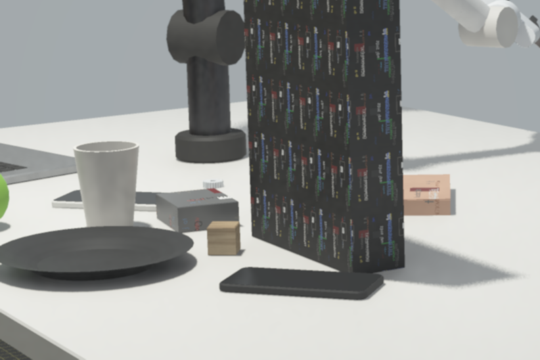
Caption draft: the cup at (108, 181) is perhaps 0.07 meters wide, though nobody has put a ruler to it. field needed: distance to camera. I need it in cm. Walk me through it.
True size: about 6.1 cm
Edges: (79, 184), (135, 182)
Apparent size = sqrt((135 - 79)^2 + (184 - 182)^2) = 56 px
Focal length: about 1650 px
Depth = focal length * true size / apparent size = 1650 * 6.1 / 56 = 179.7 cm
